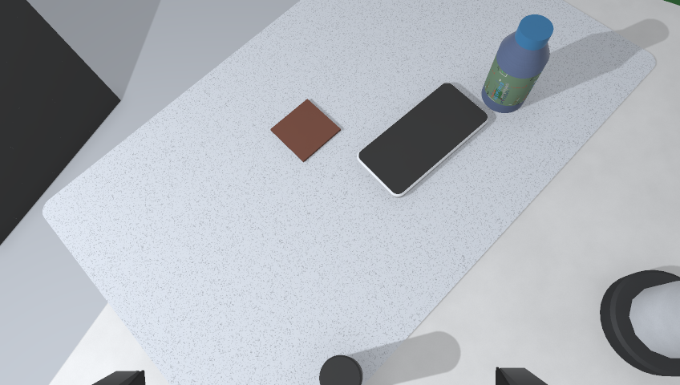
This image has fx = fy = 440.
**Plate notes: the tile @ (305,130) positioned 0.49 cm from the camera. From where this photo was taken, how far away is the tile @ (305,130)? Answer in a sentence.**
It looks closer to 0.493 m, so I'd double-check that 0.49 cm.

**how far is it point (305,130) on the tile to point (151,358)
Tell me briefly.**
0.277 m or so.

